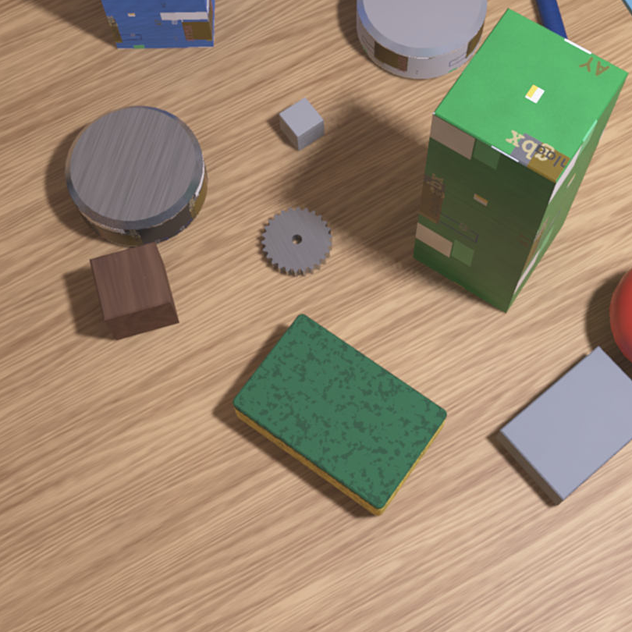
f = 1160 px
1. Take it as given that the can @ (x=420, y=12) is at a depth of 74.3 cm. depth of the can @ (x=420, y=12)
74.3 cm
